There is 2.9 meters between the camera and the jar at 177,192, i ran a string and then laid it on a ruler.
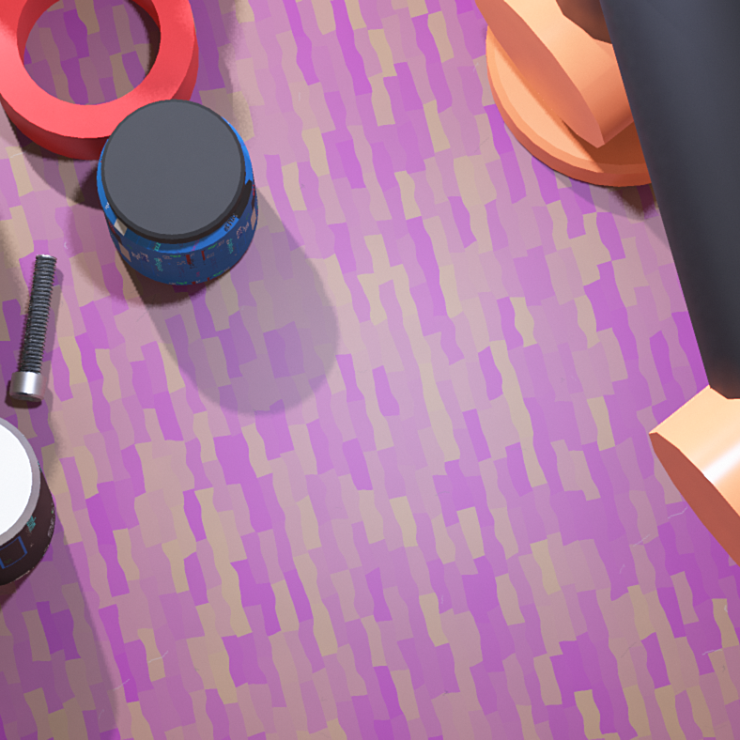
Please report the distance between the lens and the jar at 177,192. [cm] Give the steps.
Distance = 290.0 cm (as stated)
Answer: 290.0 cm
